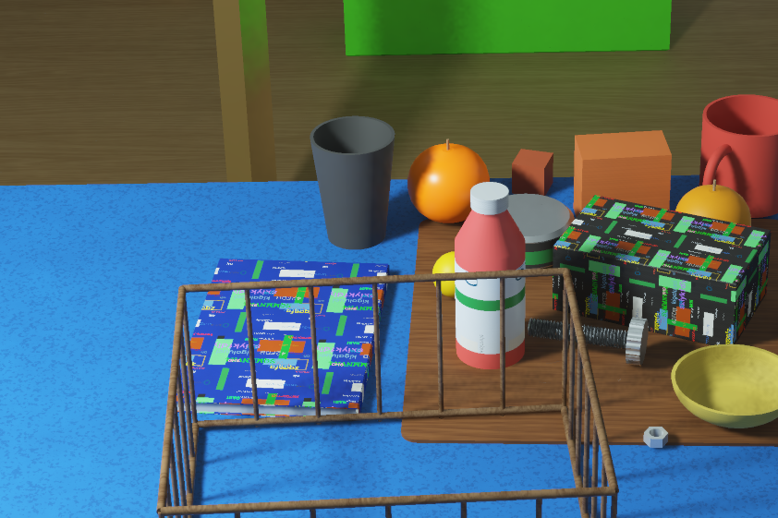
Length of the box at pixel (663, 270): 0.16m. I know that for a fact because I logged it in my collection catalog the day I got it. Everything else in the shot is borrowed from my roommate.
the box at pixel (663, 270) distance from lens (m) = 1.45
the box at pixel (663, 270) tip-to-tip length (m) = 0.16
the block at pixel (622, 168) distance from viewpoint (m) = 1.58
